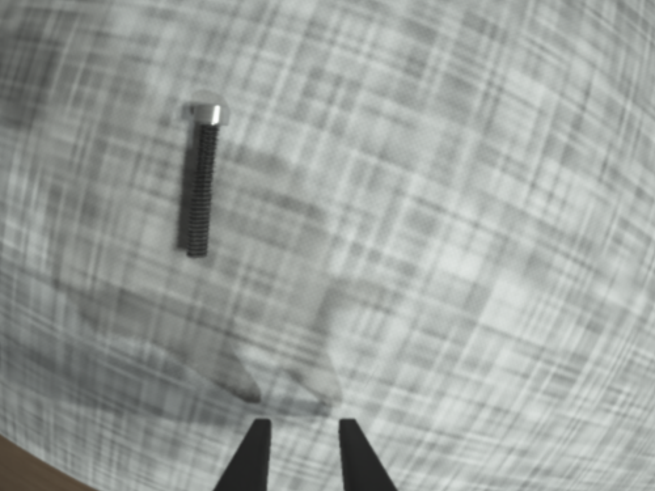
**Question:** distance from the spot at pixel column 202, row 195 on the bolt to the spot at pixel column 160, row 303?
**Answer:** Roughly 0.048 metres.

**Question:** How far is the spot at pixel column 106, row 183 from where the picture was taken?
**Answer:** Roughly 0.135 metres.

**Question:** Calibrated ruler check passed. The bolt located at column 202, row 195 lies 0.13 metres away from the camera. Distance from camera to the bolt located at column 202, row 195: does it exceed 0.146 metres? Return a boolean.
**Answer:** False

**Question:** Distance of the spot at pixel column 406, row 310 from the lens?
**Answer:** Roughly 0.147 metres.

